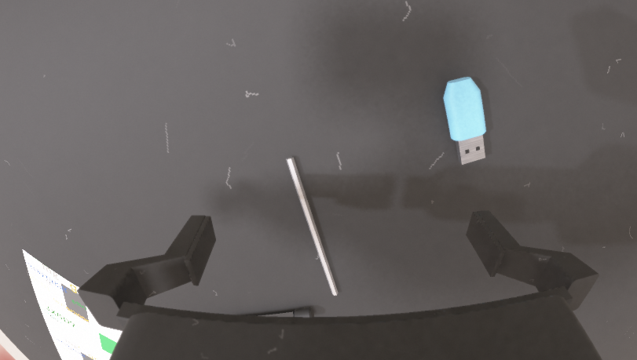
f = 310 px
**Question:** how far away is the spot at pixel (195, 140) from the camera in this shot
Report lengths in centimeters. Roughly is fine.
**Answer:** The camera sees the spot at pixel (195, 140) at a depth of 13 cm.

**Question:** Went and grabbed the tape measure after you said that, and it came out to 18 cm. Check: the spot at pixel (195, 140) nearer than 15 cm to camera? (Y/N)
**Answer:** N

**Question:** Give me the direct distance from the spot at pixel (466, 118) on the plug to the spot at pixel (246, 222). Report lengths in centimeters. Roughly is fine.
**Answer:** The 3D distance between the spot at pixel (466, 118) on the plug and the spot at pixel (246, 222) comes to 15 cm.

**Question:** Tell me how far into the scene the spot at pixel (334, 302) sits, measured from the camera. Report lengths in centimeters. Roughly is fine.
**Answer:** The spot at pixel (334, 302) has a depth from the camera of 23 cm.

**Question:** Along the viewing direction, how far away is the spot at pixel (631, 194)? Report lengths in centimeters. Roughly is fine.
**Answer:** The distance between the lens and the spot at pixel (631, 194) is 18 cm.

